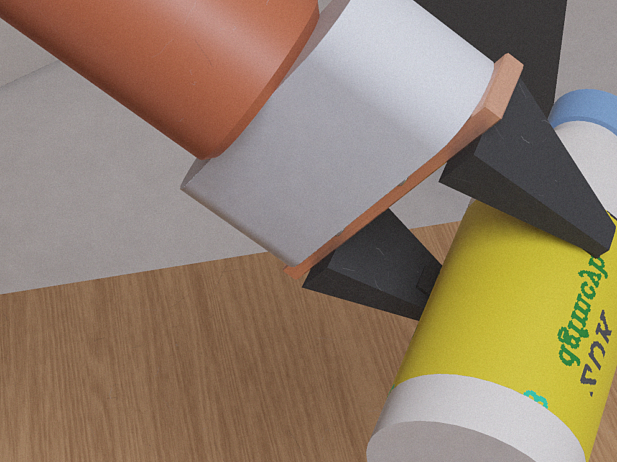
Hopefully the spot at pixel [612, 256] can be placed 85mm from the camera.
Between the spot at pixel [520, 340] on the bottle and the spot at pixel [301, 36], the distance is 97mm.
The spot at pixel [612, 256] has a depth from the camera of 364mm.
